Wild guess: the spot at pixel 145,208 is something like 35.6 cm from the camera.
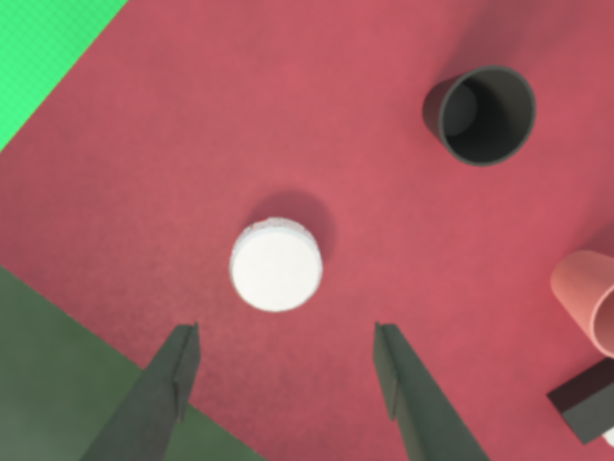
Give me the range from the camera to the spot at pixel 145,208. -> roughly 43.2 cm
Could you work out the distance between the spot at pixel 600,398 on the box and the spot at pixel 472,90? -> roughly 35.7 cm
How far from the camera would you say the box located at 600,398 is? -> roughly 49.6 cm
